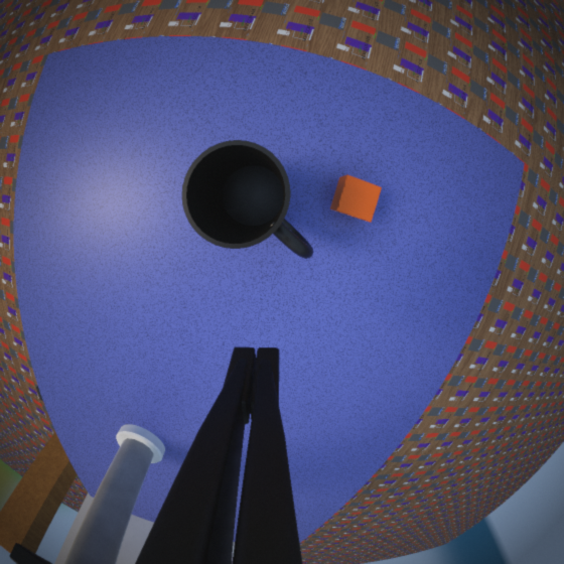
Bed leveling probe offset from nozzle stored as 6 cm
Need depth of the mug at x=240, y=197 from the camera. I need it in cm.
25 cm.
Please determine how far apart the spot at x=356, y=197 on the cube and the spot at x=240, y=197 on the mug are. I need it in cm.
11 cm.
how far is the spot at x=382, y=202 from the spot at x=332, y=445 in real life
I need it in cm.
36 cm.
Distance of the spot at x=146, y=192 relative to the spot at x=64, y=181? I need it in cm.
13 cm.
